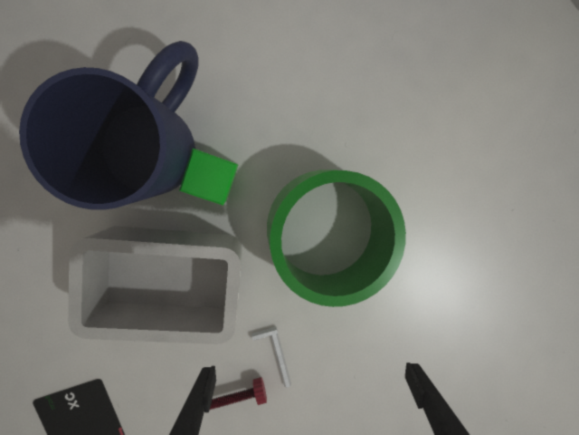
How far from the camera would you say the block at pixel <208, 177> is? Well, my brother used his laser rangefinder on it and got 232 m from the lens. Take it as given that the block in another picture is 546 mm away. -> About 232 mm, going by the photo. Is 232 m a typo?
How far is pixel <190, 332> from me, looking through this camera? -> 234 mm
